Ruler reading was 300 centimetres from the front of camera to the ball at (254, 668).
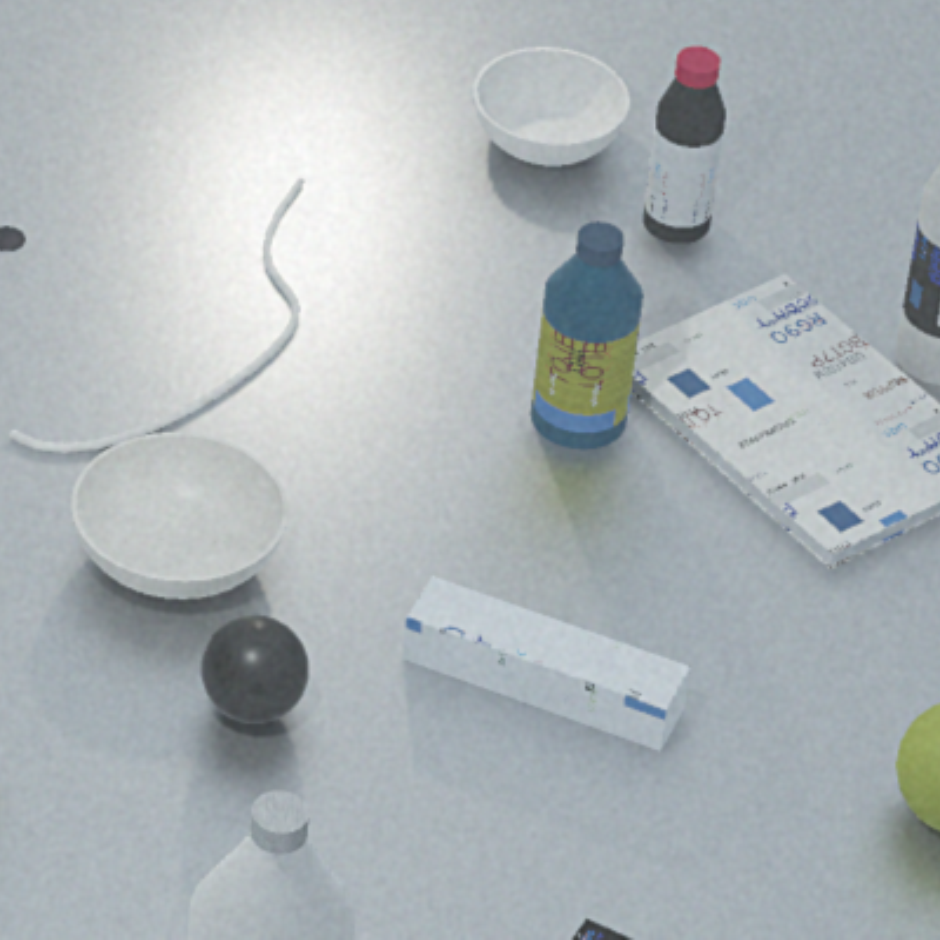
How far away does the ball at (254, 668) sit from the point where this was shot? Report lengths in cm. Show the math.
Distance = 300.0 cm (given)
So the depth is 300.0 cm.
